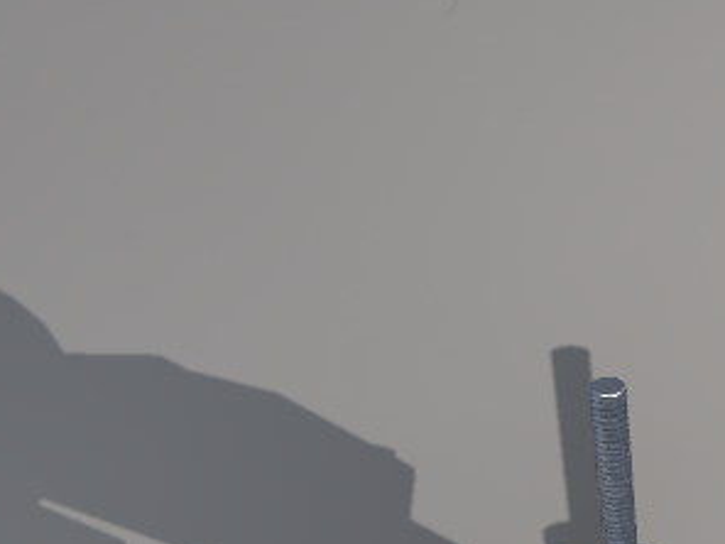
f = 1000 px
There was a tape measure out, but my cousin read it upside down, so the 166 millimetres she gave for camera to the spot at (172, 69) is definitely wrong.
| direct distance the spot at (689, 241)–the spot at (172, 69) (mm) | 72 |
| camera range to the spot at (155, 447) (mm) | 149 |
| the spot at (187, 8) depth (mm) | 123 |
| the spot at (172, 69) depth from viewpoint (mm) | 126 |
